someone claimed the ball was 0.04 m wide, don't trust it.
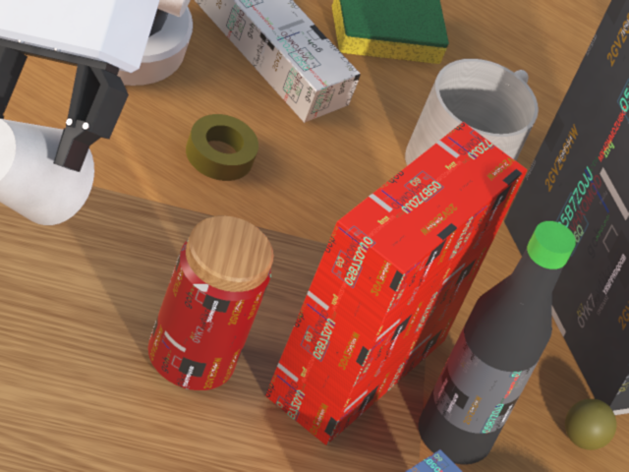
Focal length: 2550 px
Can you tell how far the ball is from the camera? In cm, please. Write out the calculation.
True size ~ 3.9 cm
Opposite edges: (572, 442), (609, 406)
Size in pixels = sqrt((609 - 572)**2 + (442 - 406)**2) = 52 px
Distance from the camera = focal length * true size / size in pixels = 2550 * 3.9 / 52 = 191.2 cm
